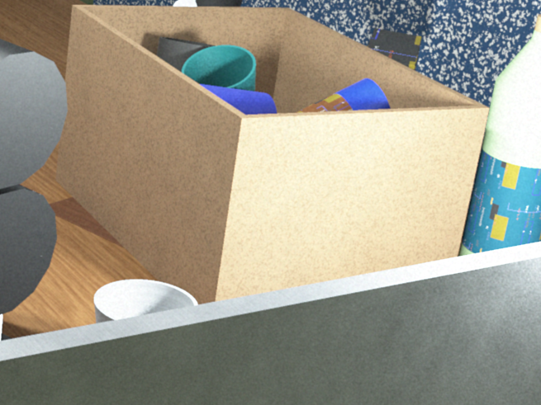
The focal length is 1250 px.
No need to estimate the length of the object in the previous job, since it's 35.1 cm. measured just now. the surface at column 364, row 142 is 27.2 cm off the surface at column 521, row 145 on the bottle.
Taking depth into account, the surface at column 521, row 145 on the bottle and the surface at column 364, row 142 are 27.2 cm apart.
